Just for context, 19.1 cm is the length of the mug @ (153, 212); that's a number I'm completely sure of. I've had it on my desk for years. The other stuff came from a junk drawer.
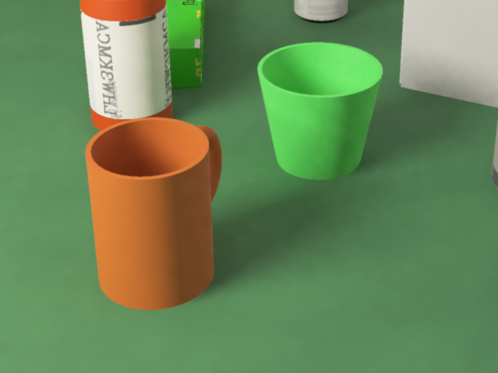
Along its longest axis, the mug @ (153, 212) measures 19.1 cm.
